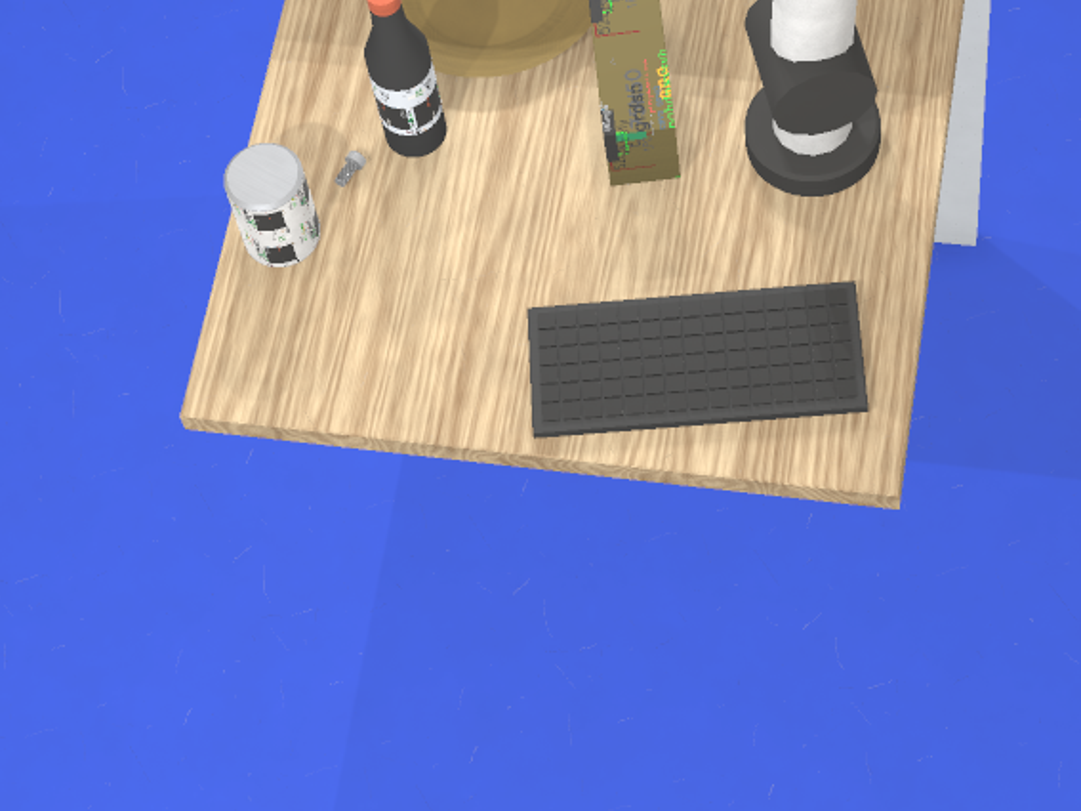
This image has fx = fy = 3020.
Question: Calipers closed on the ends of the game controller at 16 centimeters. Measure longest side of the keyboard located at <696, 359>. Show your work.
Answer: Distance ~ 273.6 cm
Edges: (531, 372), (860, 346)
Span in pixels = sqrt((860 - 531)**2 + (372 - 346)**2) = 330 px
Actual span = distance * span in pixels / focal length = 273.6 * 330 / 3020 = 29.9 cm
